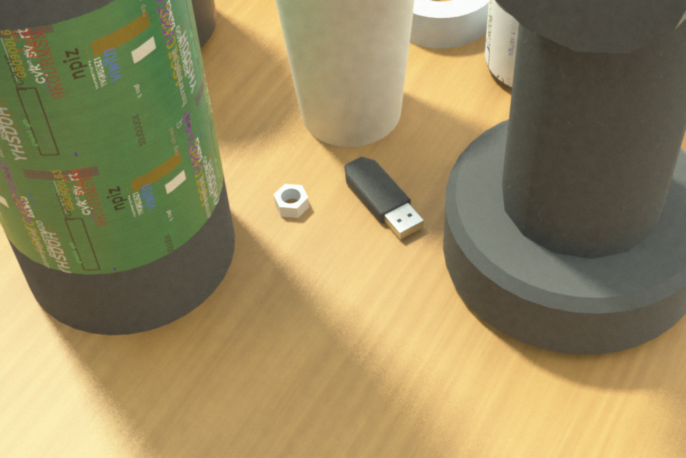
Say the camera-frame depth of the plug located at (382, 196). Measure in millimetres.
458 mm

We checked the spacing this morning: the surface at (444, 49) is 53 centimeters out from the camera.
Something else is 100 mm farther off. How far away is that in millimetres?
630 mm

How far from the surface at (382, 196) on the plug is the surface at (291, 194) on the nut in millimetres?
40 mm

